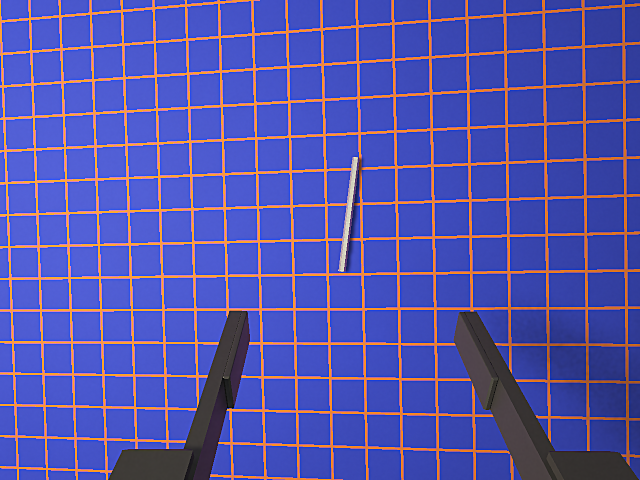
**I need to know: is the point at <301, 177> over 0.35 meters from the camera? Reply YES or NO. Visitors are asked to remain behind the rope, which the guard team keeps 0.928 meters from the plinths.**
NO

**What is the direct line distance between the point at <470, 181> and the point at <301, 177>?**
0.094 meters

